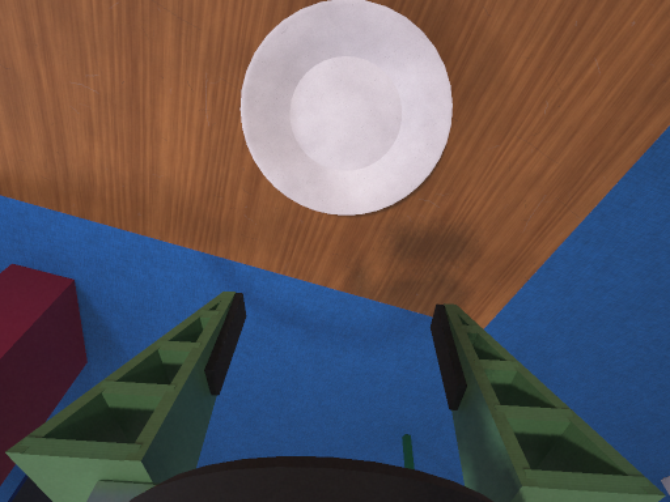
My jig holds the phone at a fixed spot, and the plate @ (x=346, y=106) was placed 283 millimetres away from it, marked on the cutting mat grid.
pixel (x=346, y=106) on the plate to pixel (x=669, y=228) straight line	1247 millimetres
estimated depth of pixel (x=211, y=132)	306 millimetres
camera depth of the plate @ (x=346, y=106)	283 millimetres
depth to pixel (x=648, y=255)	1122 millimetres
